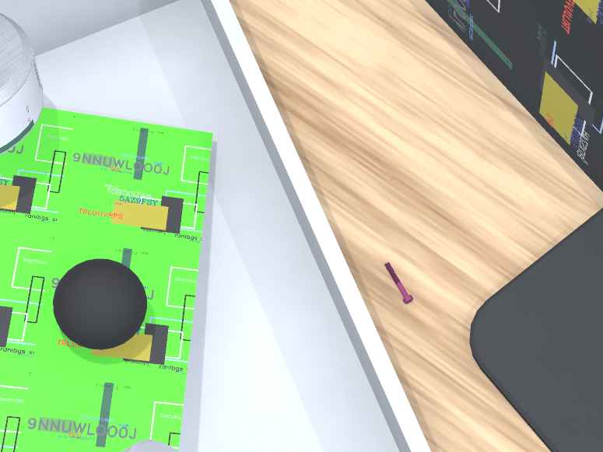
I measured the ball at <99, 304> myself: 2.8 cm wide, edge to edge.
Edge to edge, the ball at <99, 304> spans 2.8 cm.
